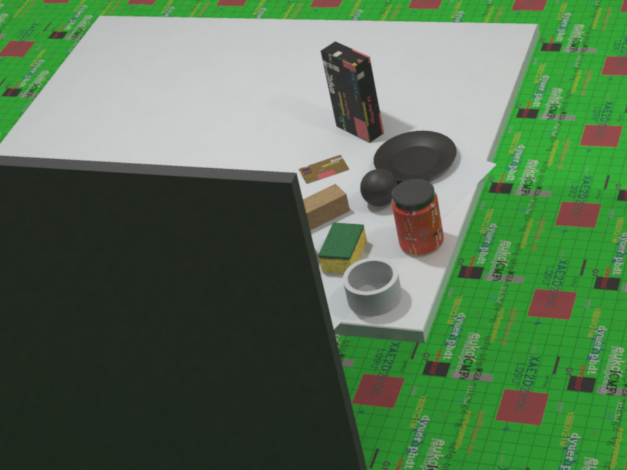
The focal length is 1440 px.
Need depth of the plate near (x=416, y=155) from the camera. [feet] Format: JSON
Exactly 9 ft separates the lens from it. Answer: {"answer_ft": 9}
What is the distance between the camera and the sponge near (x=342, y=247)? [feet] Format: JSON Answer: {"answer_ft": 8}
